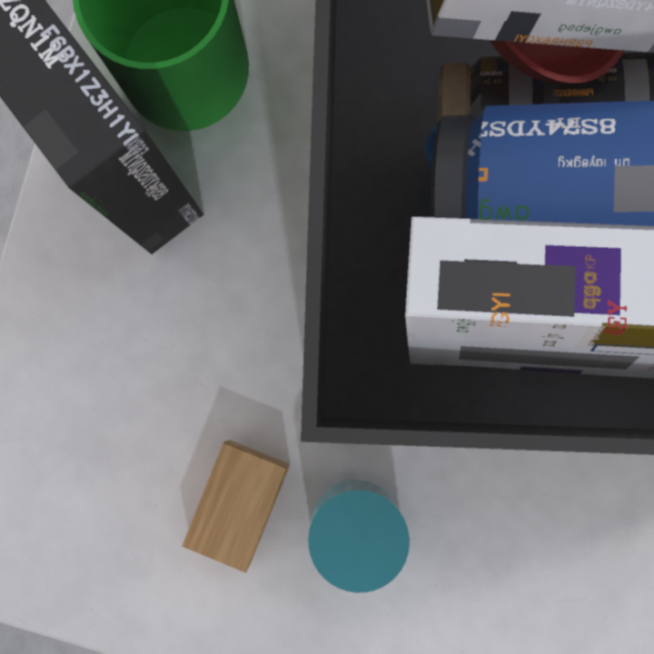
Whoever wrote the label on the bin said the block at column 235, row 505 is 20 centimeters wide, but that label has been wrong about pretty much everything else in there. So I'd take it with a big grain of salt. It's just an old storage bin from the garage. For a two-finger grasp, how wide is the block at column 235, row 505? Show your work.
Distance ~ 54.0 cm
Opposite edges: (204, 492), (268, 518)
Apparent span = sqrt((268 - 204)**2 + (518 - 492)**2) = 69 px
Focal length ~ 990 px
Actual span = distance * apparent span / focal length = 54.0 * 69 / 990 = 3.8 cm
